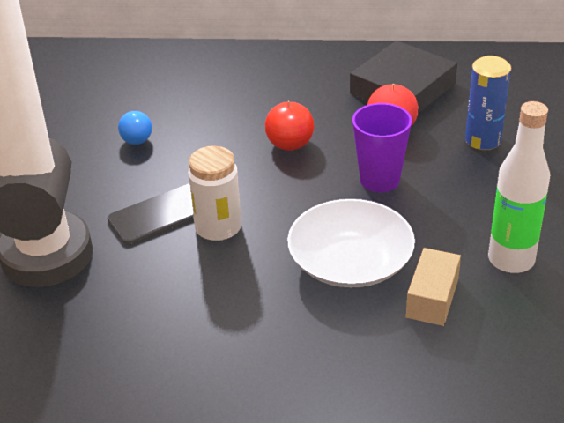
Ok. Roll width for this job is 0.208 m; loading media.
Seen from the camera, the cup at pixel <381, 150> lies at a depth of 1.345 m.
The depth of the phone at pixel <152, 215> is 1.37 m.
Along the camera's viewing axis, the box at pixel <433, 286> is 1.196 m out.
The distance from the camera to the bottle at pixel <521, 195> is 1.19 m.
